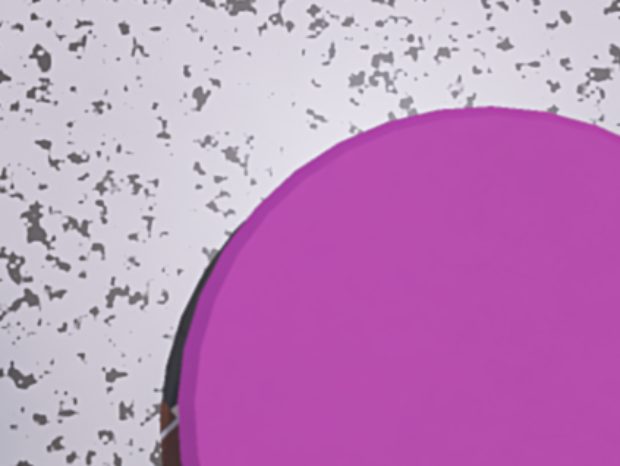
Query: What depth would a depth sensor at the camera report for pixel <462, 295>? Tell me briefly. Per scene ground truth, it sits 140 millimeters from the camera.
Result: That's 140 millimeters.
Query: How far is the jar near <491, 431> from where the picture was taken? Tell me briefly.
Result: 136 millimeters from the camera.
